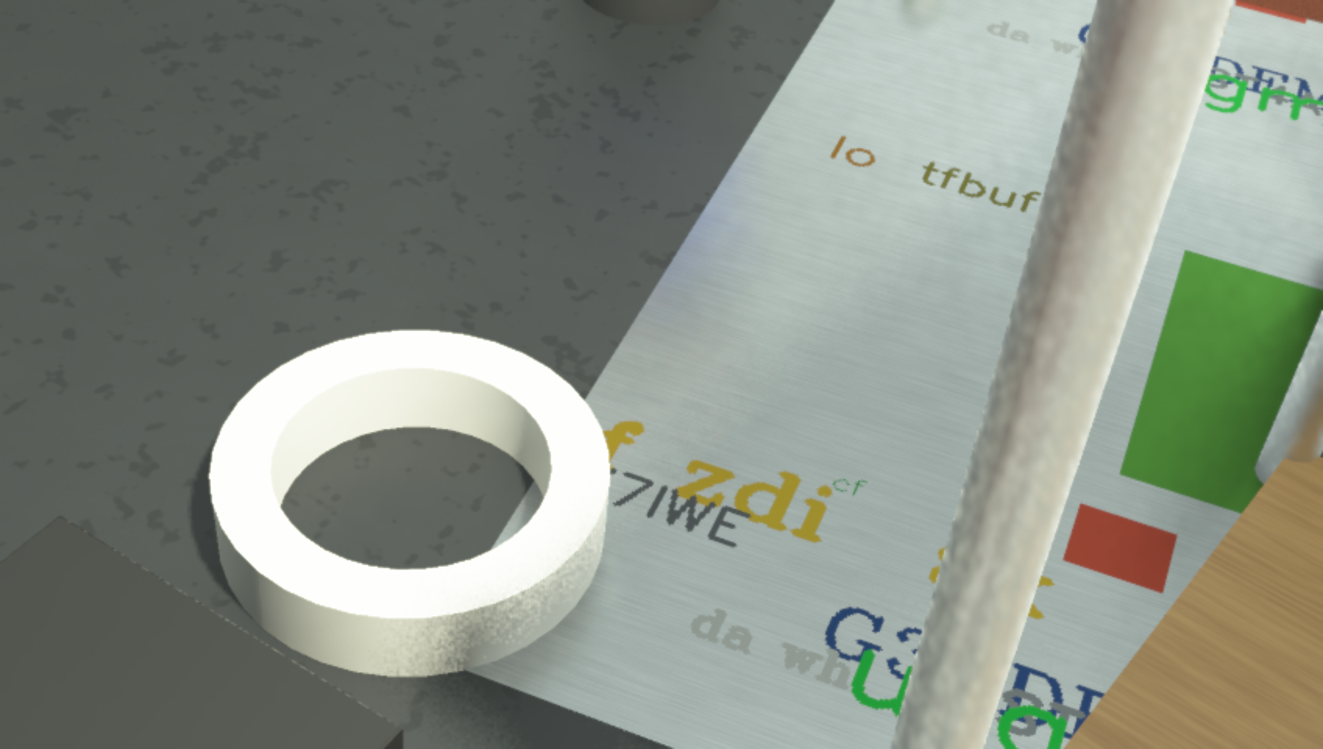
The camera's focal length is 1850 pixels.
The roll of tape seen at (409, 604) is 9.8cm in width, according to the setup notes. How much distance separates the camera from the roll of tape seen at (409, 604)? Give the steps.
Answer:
True span = 9.8 cm (as stated)
Edges: (212, 504), (606, 504)
Apparent span = 606 − 212 = 394 px
Depth = focal length × true span / apparent span = 1850 × 9.8 / 394 = 46.0 cm
